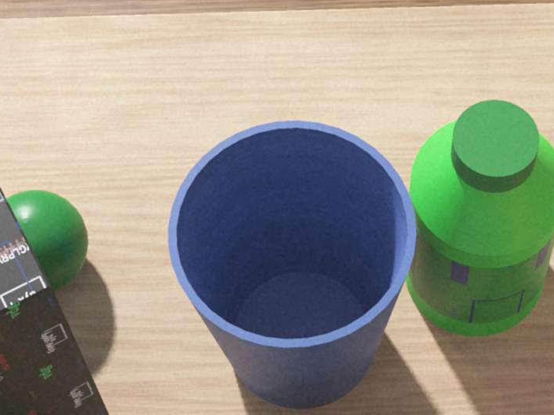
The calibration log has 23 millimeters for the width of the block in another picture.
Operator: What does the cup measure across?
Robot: About 85 millimeters.
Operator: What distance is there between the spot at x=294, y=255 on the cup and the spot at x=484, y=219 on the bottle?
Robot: They're about 107 millimeters apart.
